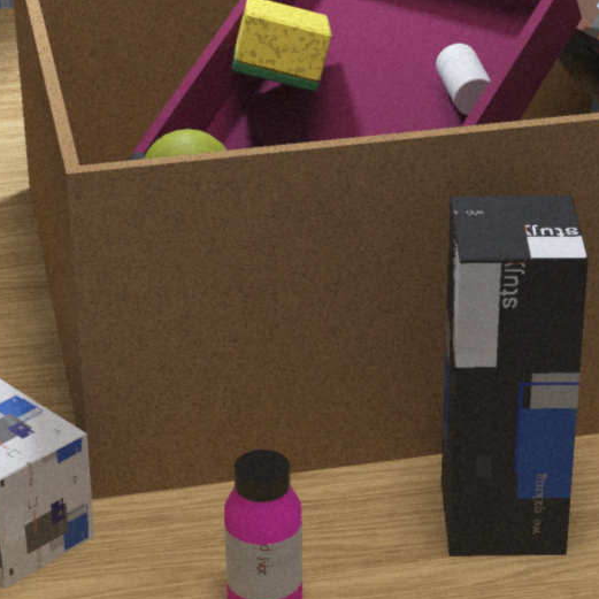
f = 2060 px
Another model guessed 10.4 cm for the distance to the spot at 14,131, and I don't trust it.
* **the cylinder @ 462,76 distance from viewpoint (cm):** 131.1
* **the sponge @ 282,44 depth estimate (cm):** 131.1
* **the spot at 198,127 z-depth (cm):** 139.2
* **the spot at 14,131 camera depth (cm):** 164.4
